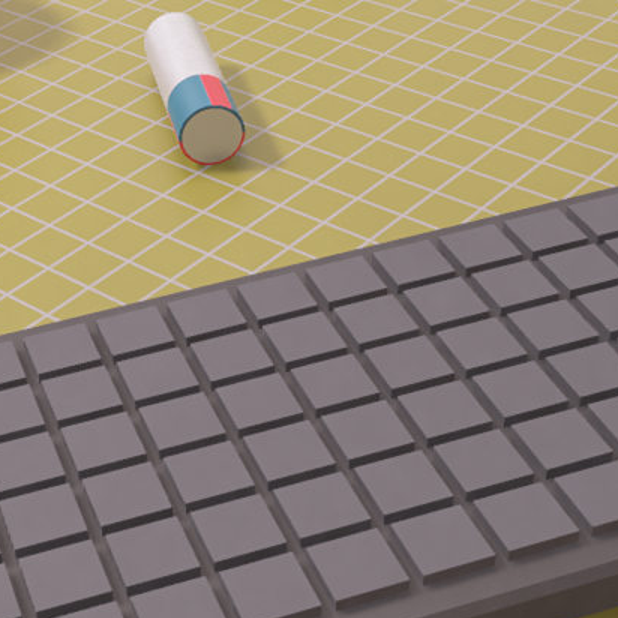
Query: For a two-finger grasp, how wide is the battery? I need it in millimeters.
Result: 20 mm
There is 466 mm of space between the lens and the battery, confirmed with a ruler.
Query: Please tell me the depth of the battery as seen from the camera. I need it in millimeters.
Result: 466 mm
